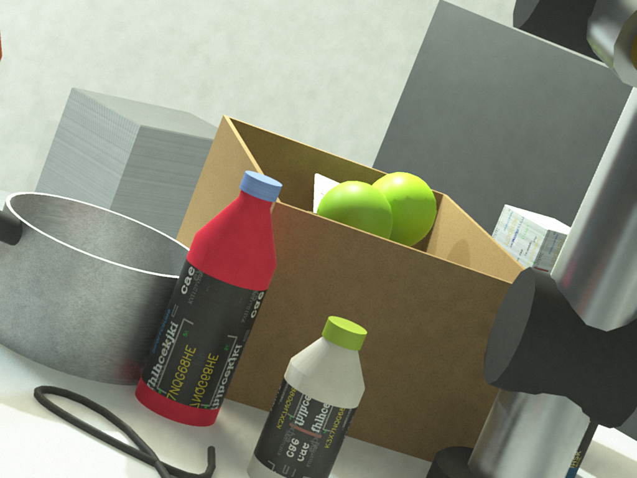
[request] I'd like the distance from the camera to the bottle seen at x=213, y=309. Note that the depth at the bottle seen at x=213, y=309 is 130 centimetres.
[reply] Based on your figure, 130 centimetres.
